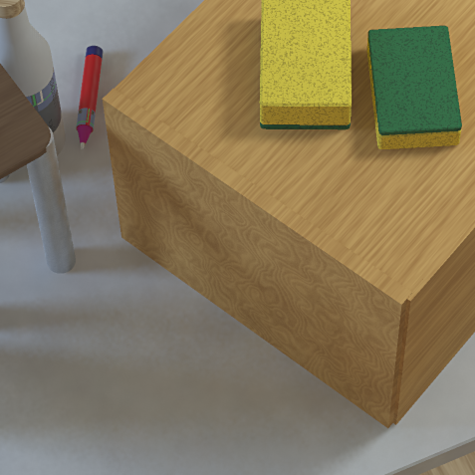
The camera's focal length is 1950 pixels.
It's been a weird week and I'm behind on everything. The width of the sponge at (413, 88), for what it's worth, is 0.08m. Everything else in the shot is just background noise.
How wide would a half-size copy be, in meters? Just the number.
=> 0.04
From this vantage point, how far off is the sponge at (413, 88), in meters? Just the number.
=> 1.83
